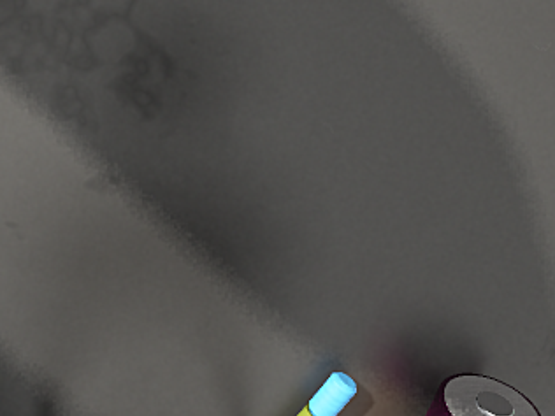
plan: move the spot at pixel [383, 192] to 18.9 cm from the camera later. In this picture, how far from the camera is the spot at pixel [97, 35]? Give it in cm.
about 7.7 cm
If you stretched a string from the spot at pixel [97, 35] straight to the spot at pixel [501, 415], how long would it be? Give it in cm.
about 12.5 cm
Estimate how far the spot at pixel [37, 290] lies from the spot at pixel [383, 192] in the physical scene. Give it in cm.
about 7.8 cm
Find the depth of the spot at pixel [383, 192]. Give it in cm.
about 9.8 cm
